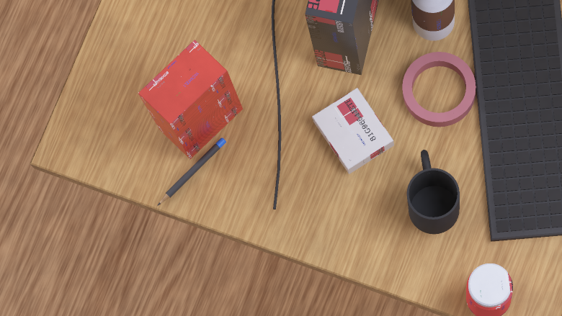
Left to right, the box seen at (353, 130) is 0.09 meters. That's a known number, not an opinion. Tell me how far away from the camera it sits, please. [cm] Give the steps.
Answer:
Physical size = 9.0 cm (as stated)
Endpoints: (330, 146), (375, 115)
Size in the image = √((375 - 330)² + (146 - 115)²) = 55 px
Focal length ≈ 1740 px
Distance = focal length · physical size / size in the image = 1740 · 9.0 / 55 = 284.7 cm
